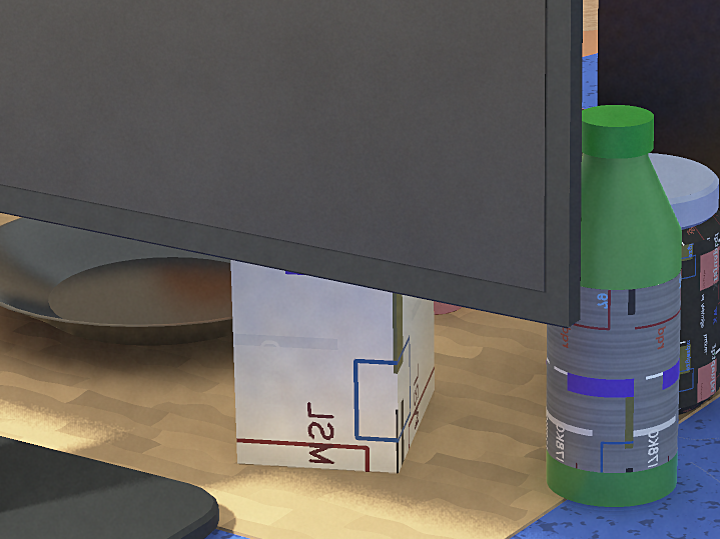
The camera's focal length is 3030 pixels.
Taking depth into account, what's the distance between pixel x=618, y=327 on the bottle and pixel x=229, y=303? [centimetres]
29.4
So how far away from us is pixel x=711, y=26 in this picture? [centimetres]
142
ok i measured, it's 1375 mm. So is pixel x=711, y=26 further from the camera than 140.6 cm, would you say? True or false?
False.
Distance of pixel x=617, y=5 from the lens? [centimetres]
140.5
